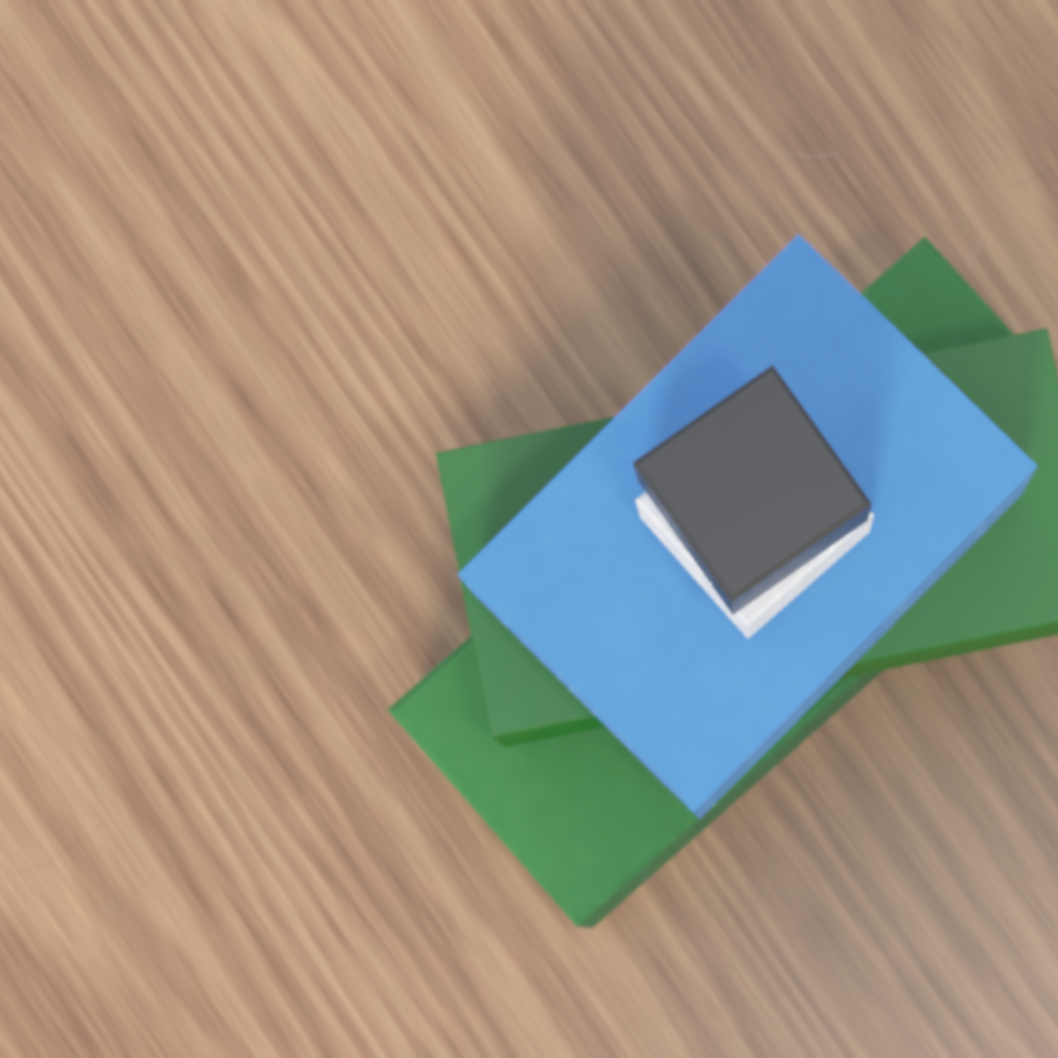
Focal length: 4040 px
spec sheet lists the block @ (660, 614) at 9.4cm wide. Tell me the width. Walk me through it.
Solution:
Actual size: about 9.4 cm (from the question)
Answer: 9.4 cm
